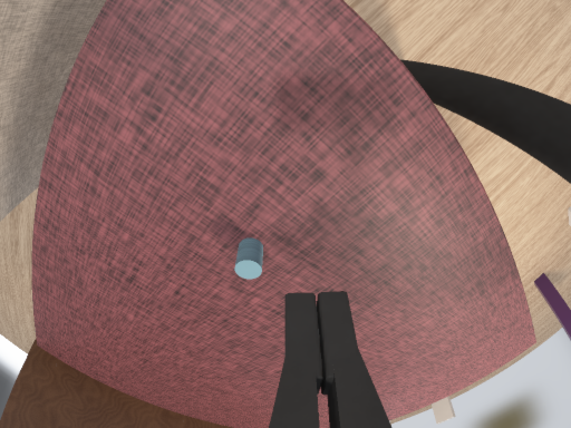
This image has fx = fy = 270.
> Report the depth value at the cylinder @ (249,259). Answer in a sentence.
The cylinder @ (249,259) has a depth from the camera of 19 cm.
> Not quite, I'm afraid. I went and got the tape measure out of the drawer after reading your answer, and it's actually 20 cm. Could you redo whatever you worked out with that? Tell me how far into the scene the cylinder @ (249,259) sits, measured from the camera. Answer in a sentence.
Relative to the camera, the cylinder @ (249,259) sits at a depth of 20 cm.
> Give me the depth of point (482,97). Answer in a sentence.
The distance between the lens and point (482,97) is 32 cm.
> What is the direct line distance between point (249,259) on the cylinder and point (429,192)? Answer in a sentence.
The segment joining point (249,259) on the cylinder and point (429,192) has a length of 15 cm.
